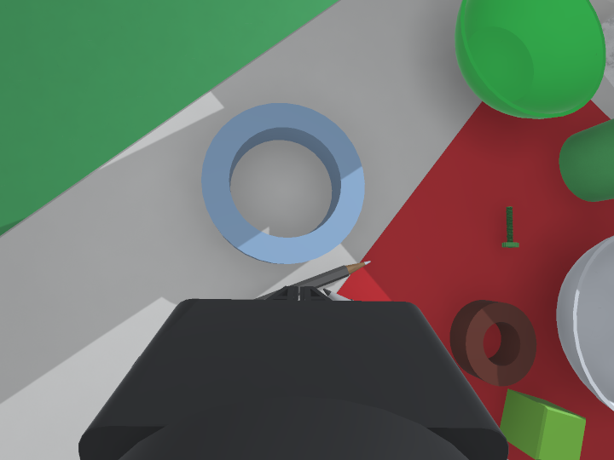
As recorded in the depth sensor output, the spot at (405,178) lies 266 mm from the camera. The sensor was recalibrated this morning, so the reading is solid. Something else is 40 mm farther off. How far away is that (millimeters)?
That would be 306 mm.
